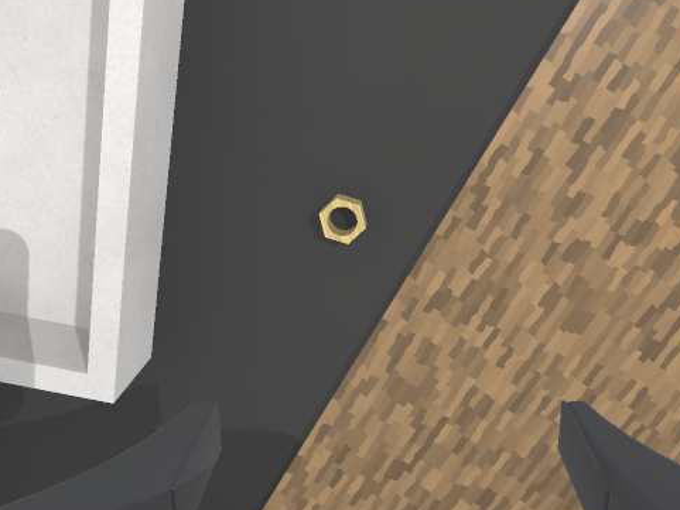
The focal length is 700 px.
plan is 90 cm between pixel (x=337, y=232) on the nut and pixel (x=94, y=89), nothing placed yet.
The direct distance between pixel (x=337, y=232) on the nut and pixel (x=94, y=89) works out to 6.2 cm.
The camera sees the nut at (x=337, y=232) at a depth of 16.4 cm.
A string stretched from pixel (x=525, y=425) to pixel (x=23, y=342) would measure 94.7 cm.
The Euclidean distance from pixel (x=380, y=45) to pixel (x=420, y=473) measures 98.7 cm.
